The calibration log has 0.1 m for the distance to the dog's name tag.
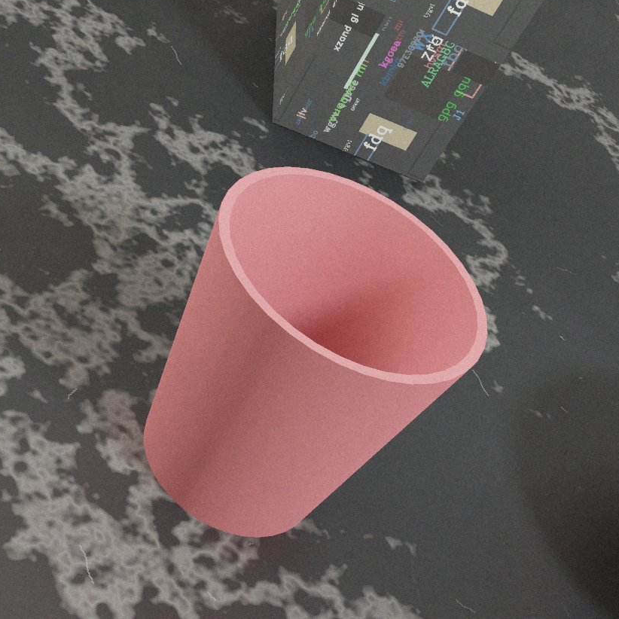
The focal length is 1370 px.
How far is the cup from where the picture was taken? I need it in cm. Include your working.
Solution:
Actual size ≈ 7.0 cm
Edge pixels: (204, 254), (379, 449)
Size in the image = √((379 − 204)² + (449 − 254)²) = 262 px
Depth = focal length × actual size / size in the image = 1370 × 7.0 / 262 = 36.6 cm
